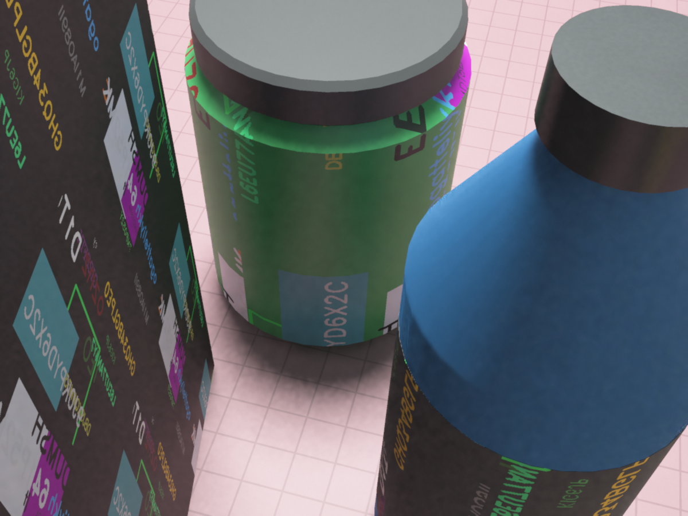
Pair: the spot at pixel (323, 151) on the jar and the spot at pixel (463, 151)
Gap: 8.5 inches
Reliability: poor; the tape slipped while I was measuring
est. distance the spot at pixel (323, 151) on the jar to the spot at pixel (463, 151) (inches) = 6.3
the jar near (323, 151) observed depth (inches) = 8.6
